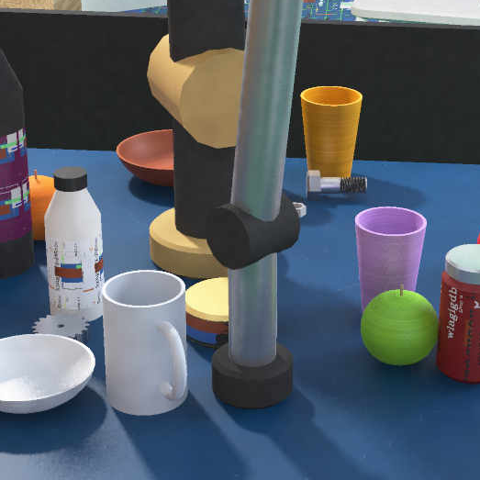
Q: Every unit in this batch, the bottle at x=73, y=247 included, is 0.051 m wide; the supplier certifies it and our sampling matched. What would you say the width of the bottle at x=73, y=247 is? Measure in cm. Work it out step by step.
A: True size = 5.1 cm (given)
There's nothing to calculate: the width is 5.1 cm.
